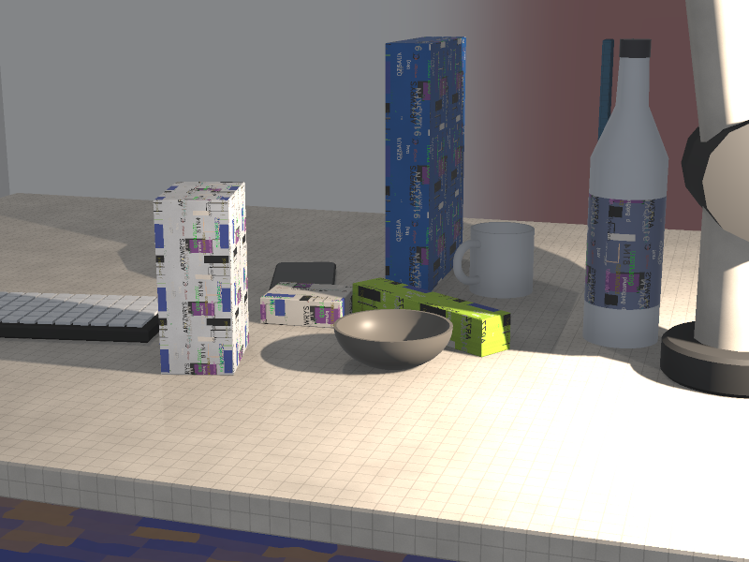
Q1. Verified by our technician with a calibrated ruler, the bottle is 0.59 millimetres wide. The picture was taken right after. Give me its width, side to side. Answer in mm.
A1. Roughly 75 millimetres. The 0.59 millimetres figure must have the wrong number or unit.

